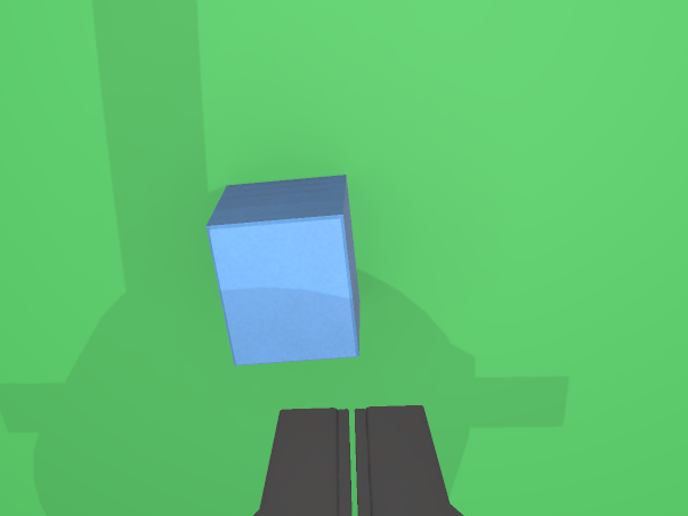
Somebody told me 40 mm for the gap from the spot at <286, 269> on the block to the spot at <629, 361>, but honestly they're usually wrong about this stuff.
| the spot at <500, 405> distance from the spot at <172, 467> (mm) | 90 |
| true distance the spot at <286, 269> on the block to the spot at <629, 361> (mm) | 92 |
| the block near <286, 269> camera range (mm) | 140 |
